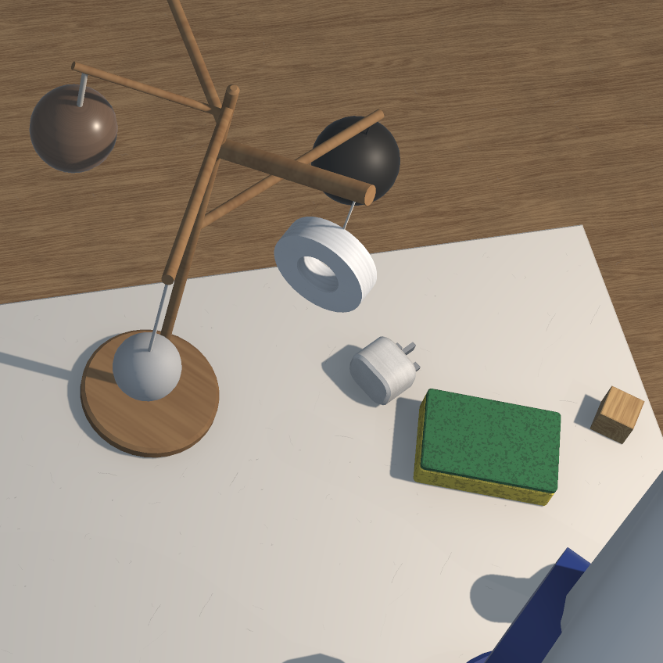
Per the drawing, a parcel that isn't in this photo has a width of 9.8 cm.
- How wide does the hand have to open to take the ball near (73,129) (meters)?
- Around 0.06 m across.
